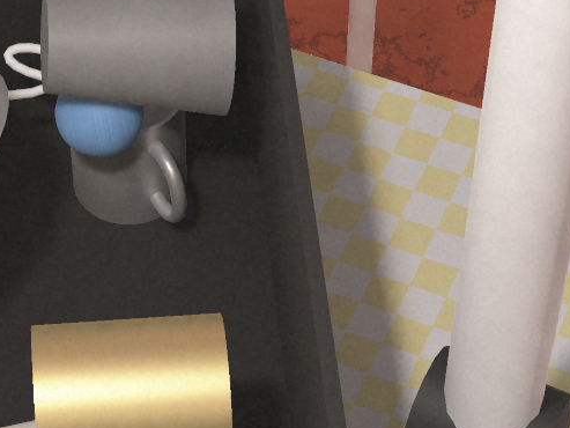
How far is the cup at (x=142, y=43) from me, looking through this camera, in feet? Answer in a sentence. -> The cup at (x=142, y=43) has a depth from the camera of 4.8 ft.
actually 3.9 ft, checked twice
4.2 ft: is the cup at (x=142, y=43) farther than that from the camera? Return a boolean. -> false
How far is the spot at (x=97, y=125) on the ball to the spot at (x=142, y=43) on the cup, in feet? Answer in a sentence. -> A string stretched from the spot at (x=97, y=125) on the ball to the spot at (x=142, y=43) on the cup would measure 0.2 ft.
